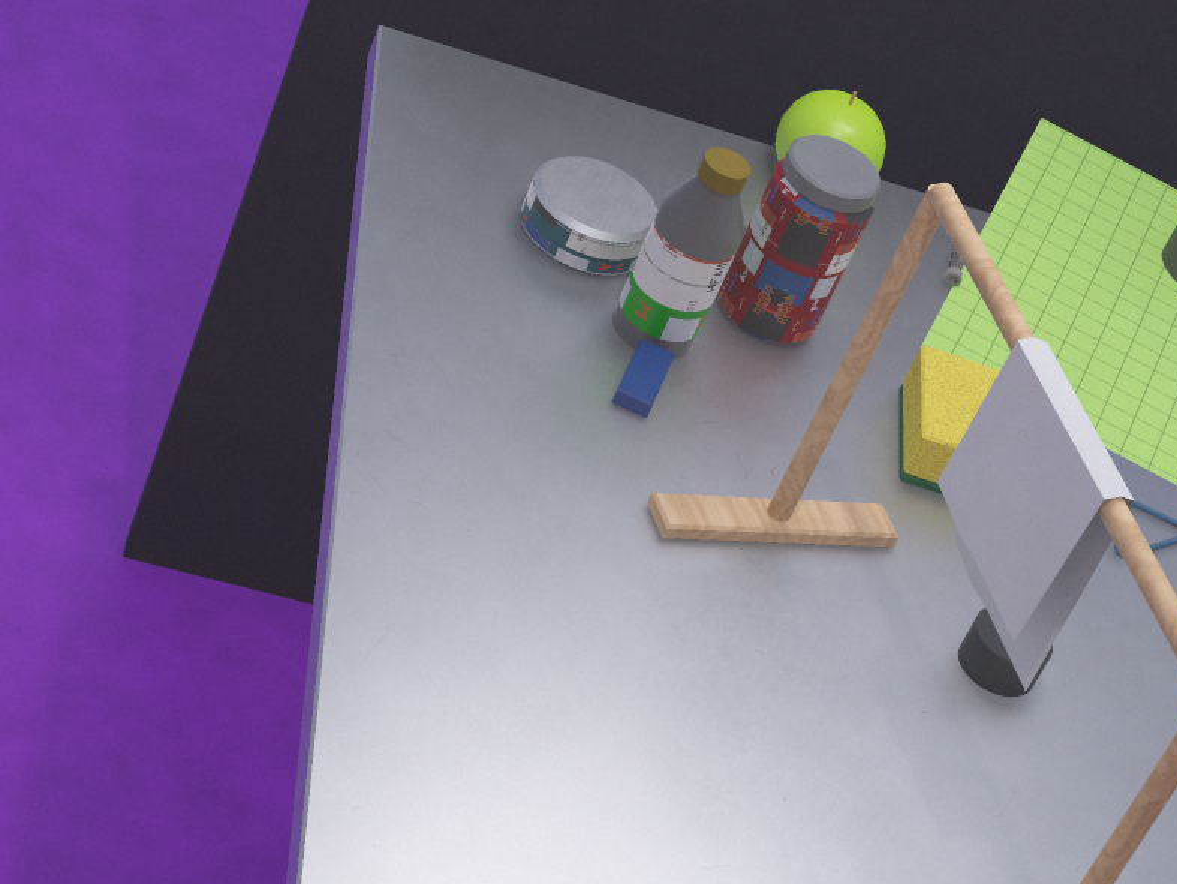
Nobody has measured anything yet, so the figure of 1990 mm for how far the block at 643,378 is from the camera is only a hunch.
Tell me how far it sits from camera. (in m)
Approx. 2.05 m.
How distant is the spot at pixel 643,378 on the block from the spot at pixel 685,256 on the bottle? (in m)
Approx. 0.08 m.
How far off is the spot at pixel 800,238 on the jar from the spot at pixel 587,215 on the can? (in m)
Approx. 0.14 m.
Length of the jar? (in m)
Approx. 0.14 m.
